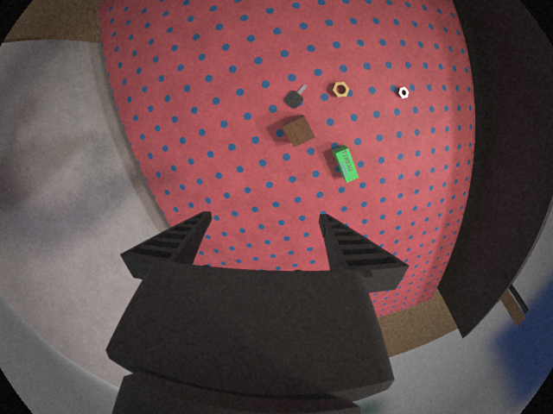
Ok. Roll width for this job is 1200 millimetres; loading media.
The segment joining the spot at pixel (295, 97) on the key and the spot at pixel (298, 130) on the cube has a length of 64 millimetres.
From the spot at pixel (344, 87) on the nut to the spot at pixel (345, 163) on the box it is 135 millimetres.
